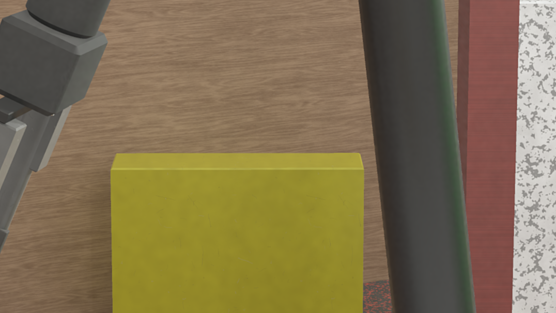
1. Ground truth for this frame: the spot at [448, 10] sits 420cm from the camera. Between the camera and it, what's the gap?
420cm
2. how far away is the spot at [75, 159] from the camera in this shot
384.5cm
